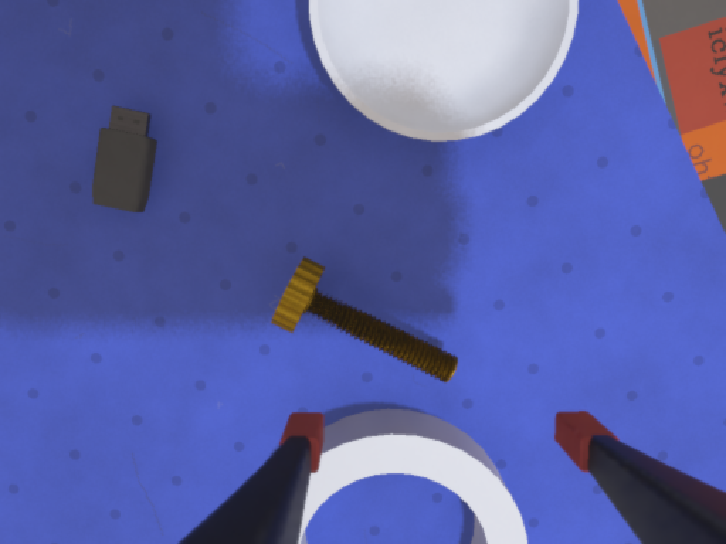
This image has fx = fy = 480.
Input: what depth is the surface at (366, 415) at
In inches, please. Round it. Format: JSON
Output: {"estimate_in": 8}
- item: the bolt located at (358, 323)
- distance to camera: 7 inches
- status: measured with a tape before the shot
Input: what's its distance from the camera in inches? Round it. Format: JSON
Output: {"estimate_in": 7}
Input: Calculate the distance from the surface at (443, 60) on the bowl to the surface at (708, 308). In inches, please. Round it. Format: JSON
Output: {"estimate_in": 6}
